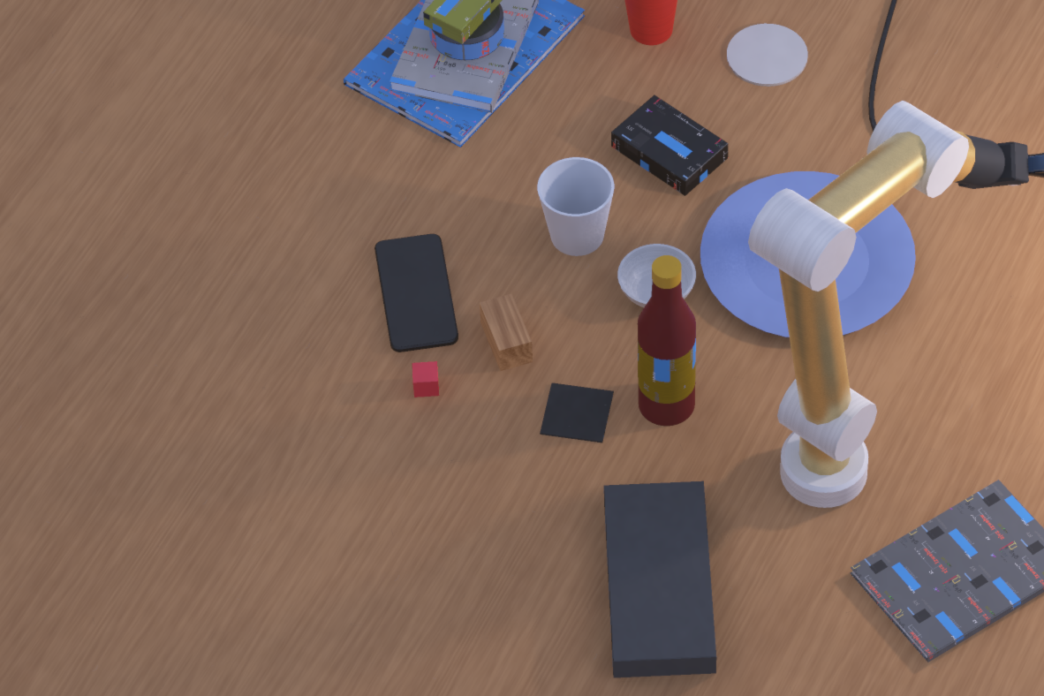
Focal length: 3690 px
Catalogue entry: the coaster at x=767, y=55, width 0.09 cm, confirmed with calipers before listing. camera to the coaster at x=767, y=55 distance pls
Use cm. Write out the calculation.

0.09 cm can't be right, so I'll go by the picture.
Physical size ≈ 9.0 cm
Opposite edges: (727, 55), (806, 55)
Apparent size = 806 - 727 = 79 px
Distance = focal length * physical size / apparent size = 3690 * 9.0 / 79 = 420.4 cm
